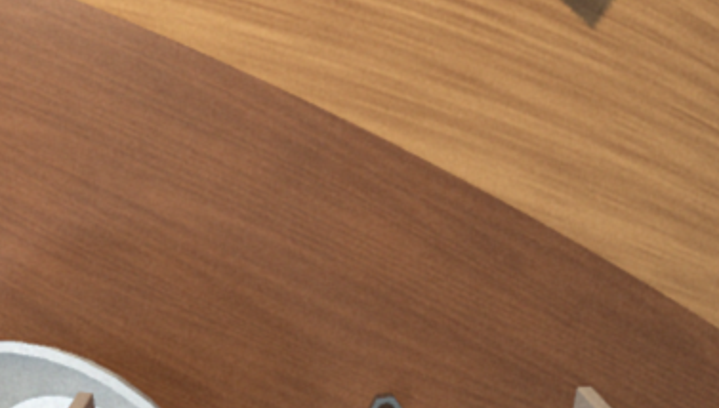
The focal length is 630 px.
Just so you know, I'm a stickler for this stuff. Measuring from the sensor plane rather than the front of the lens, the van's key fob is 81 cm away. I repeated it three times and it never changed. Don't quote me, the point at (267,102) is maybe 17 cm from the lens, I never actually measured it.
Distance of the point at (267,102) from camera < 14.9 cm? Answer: no
